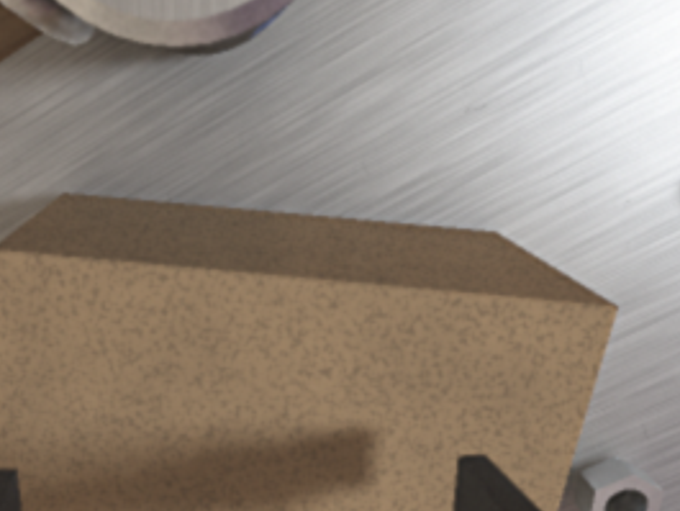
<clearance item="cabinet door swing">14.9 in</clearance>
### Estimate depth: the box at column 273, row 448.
7.3 in

